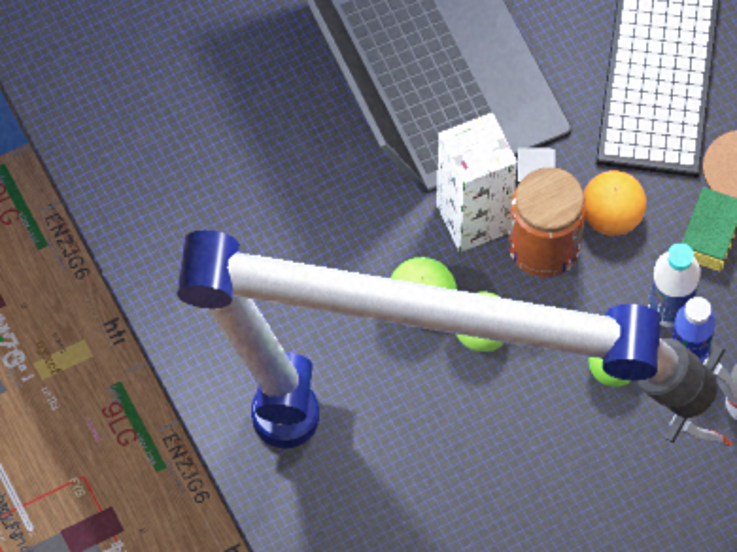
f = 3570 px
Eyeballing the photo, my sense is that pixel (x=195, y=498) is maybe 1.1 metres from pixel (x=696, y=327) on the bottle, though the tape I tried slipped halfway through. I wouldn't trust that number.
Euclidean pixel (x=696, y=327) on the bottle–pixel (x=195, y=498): 1 metre
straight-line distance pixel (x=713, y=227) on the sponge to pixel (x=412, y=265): 0.4 metres
